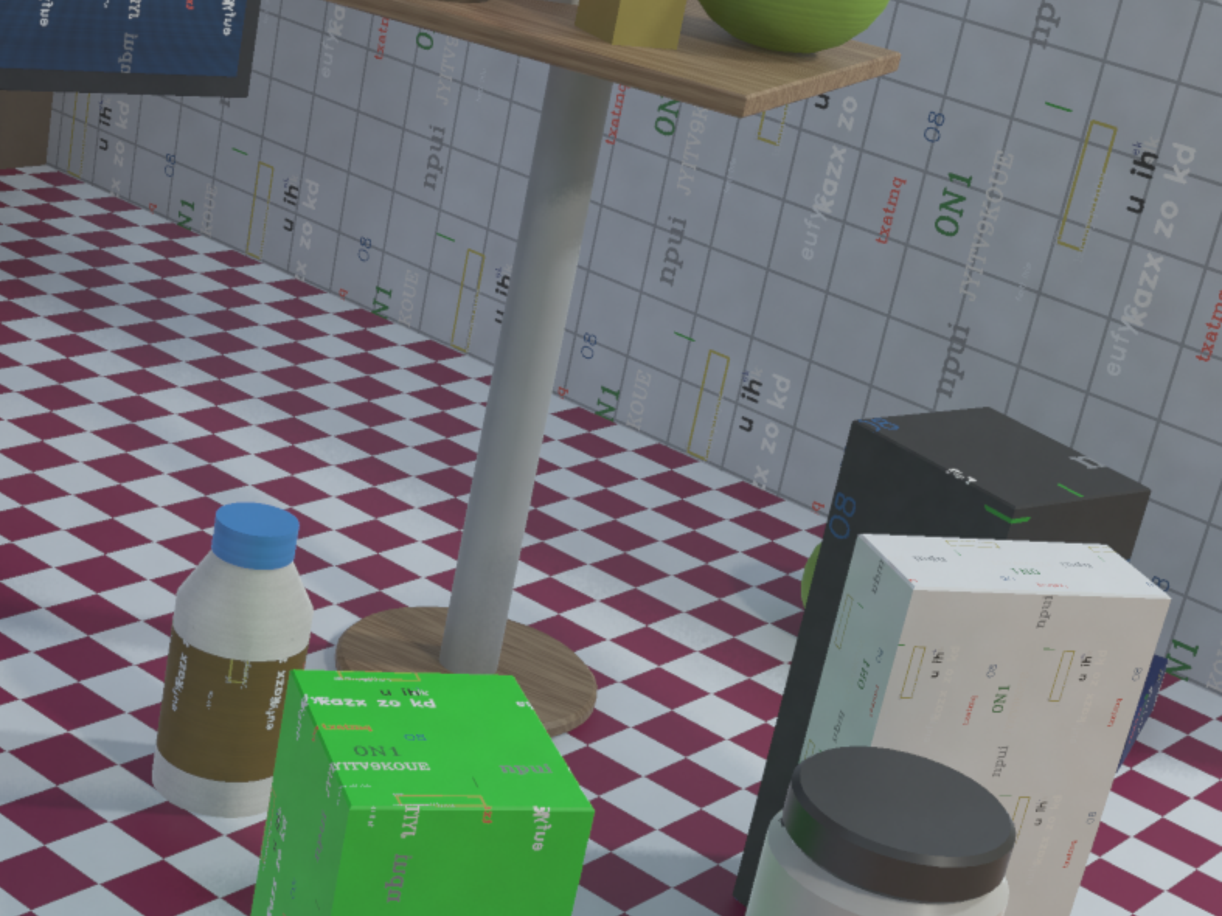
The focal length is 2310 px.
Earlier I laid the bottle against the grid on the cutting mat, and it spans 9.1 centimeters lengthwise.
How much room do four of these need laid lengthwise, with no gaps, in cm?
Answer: 36.4 centimeters.
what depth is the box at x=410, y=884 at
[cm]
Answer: 51 centimeters.
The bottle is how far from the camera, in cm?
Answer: 64.6 centimeters.
